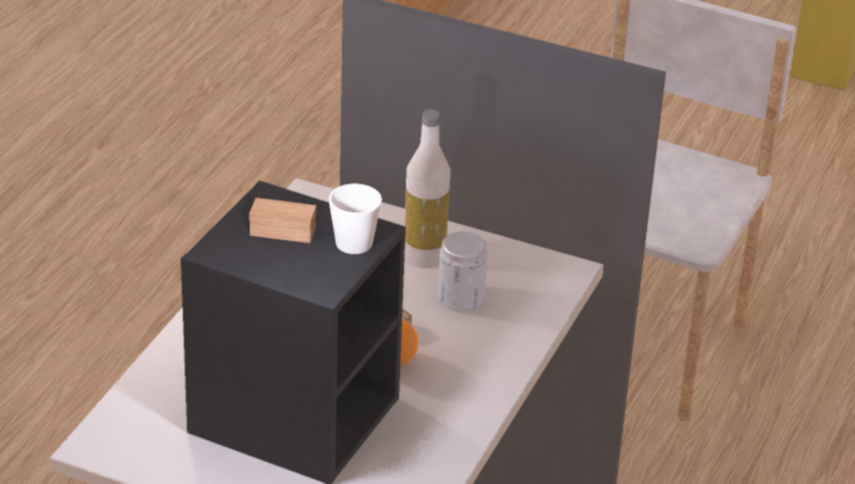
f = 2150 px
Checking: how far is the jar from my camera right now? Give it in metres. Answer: 3.67
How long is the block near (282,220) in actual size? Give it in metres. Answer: 0.1
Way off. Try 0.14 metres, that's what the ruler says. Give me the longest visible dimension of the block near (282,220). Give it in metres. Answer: 0.14
